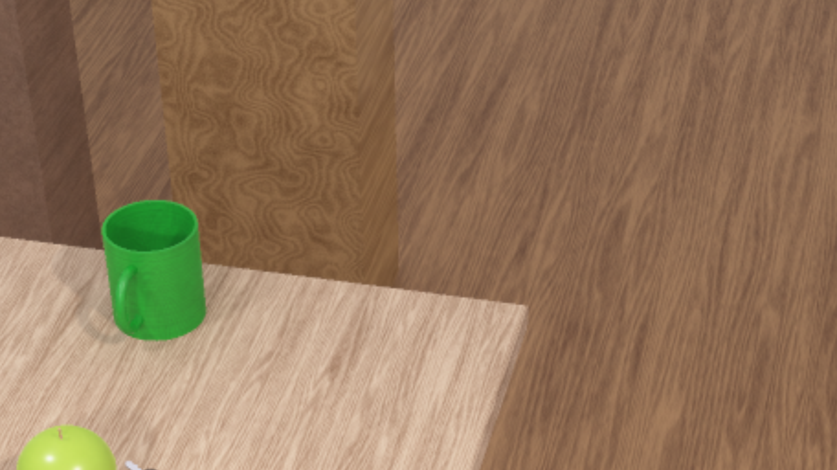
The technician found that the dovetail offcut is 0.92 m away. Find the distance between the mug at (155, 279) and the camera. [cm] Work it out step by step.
Physical size ~ 8.5 cm
Endpoints: (108, 275), (201, 265)
Size in the image = sqrt((201 - 108)**2 + (275 - 265)**2) = 94 px
Focal length ~ 1990 px
Depth = focal length * physical size / size in the image = 1990 * 8.5 / 94 = 179.9 cm
